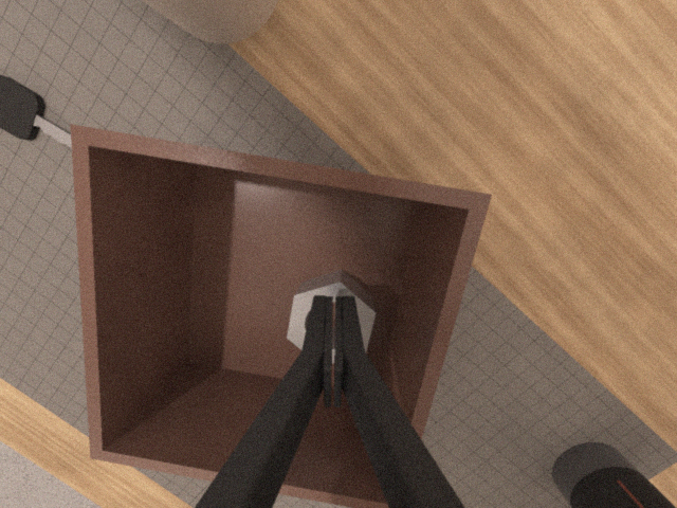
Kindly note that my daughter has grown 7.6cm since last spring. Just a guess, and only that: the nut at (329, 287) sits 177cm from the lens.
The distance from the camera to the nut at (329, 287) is 13cm.
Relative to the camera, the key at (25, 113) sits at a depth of 14cm.
